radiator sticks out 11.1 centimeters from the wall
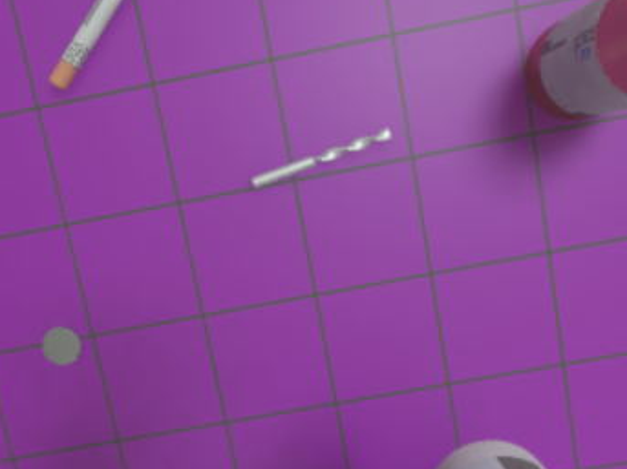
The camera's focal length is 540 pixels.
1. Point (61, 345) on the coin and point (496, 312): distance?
20.5 centimeters
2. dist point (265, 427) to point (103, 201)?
13.2 centimeters
